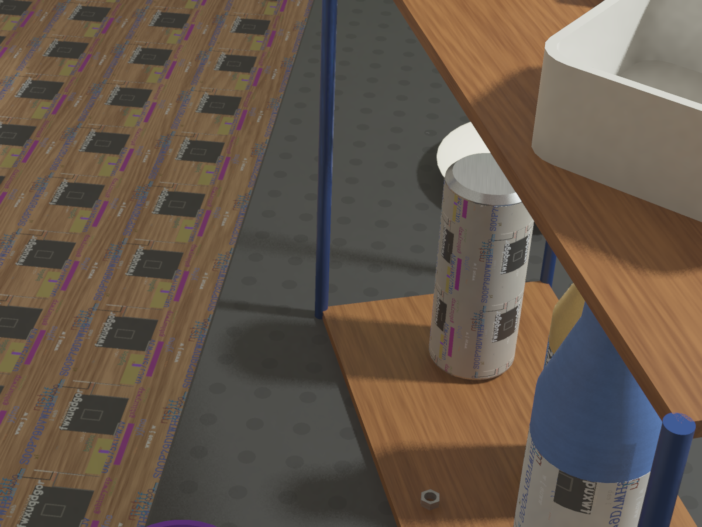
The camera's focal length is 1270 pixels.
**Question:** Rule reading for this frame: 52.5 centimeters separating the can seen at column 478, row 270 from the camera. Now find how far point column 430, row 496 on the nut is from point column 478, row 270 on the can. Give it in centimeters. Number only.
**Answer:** 9.4

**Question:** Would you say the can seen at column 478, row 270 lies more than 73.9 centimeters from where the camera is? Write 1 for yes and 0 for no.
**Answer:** 0

